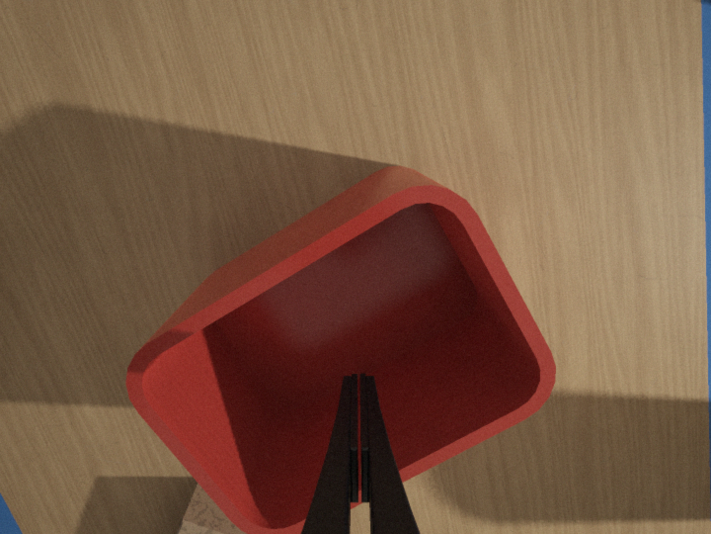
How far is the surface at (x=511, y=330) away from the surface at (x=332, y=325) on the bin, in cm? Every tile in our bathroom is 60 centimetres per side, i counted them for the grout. approx. 8.1 centimetres
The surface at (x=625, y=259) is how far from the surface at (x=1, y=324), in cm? approx. 28.3 centimetres
